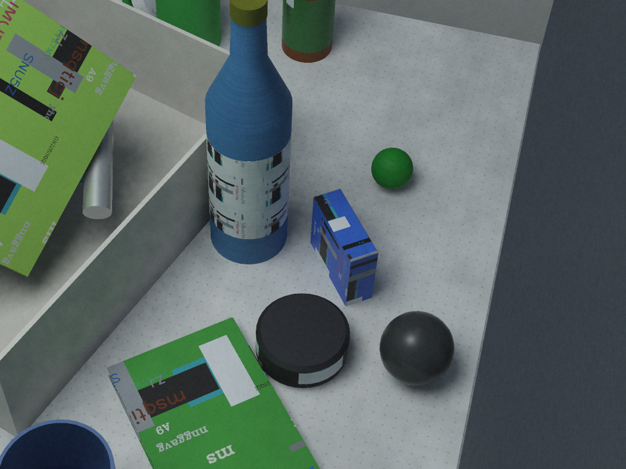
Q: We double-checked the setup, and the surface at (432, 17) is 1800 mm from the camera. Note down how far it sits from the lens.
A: 1800 mm
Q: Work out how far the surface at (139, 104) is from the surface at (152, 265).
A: 269 mm
